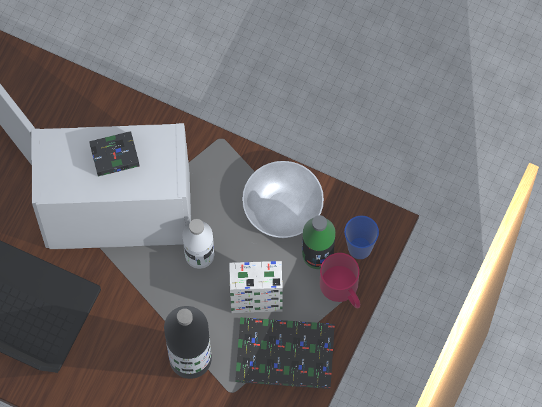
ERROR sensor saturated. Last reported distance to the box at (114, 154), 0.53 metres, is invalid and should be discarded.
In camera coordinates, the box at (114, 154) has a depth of 4.62 metres.
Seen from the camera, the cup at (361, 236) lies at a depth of 4.89 metres.
